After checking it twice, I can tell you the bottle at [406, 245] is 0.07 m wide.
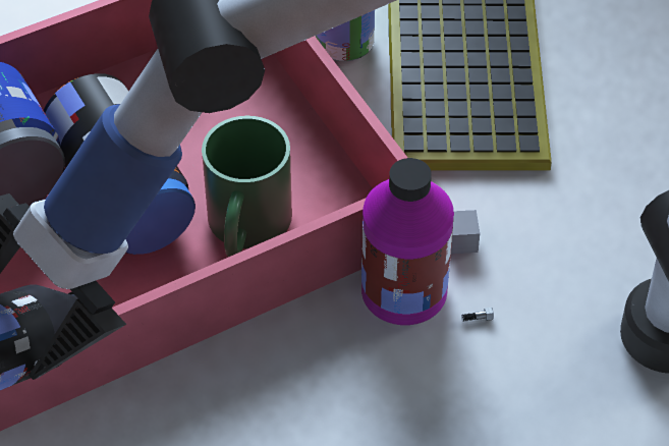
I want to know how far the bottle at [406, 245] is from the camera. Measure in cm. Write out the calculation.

Actual size ≈ 7.0 cm (from the question)
Edge pixels: (363, 240), (451, 242)
Size in the image = √((451 - 363)² + (242 - 240)²) = 88 px
Focal length ≈ 1730 px
Depth = focal length · actual size / size in the image = 1730 · 7.0 / 88 = 137.6 cm
